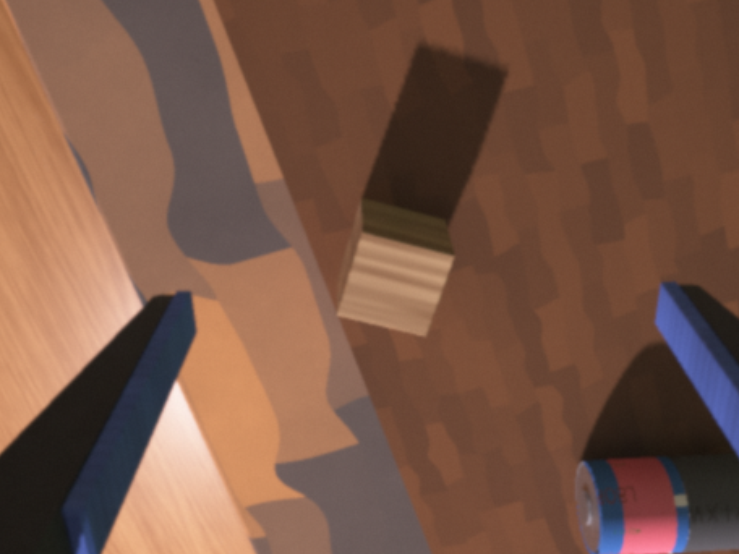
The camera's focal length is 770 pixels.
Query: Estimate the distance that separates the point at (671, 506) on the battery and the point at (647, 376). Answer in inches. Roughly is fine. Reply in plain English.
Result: The vector from the point at (671, 506) on the battery to the point at (647, 376) has a length of 2 inches.
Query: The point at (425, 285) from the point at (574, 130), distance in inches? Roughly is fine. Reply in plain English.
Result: A string stretched from the point at (425, 285) to the point at (574, 130) would measure 3 inches.
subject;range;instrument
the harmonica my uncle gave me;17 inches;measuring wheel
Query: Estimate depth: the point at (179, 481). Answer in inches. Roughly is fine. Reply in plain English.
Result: The depth at the point at (179, 481) is 57 inches.
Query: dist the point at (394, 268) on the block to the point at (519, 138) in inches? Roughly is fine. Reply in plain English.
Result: The Euclidean distance from the point at (394, 268) on the block to the point at (519, 138) measures 2 inches.
